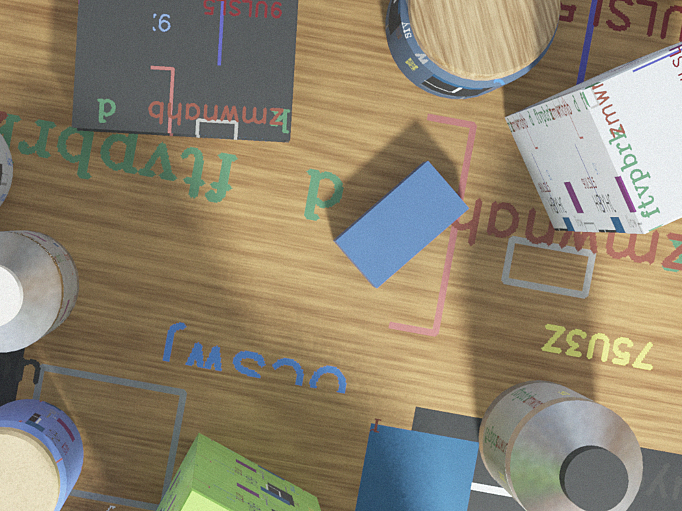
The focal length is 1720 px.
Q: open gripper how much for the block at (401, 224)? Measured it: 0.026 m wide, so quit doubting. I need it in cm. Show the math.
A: Actual size ~ 2.6 cm (your figure)
No estimate is needed, so the answer is 2.6 cm.
